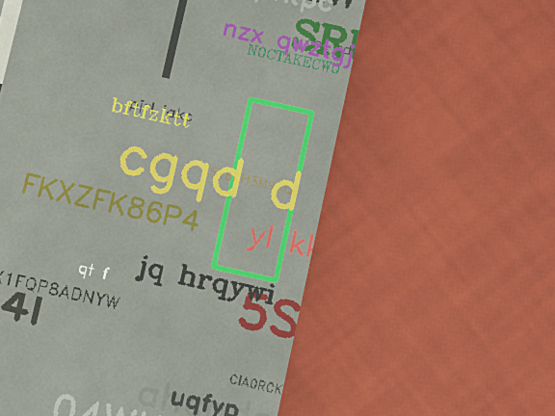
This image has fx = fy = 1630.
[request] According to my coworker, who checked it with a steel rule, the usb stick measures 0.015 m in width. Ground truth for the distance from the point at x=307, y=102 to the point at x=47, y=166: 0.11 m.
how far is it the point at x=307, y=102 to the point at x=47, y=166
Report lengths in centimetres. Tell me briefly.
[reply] The 3D distance between the point at x=307, y=102 and the point at x=47, y=166 comes to 11 cm.
